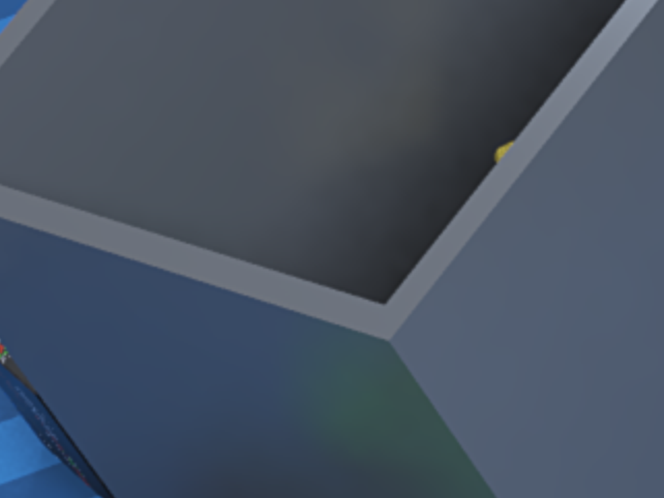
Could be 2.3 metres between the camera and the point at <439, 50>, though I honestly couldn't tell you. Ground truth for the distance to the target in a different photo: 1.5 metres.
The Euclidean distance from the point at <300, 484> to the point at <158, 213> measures 0.15 metres.
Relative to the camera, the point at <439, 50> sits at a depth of 2.72 metres.
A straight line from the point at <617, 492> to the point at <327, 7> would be 0.29 metres long.
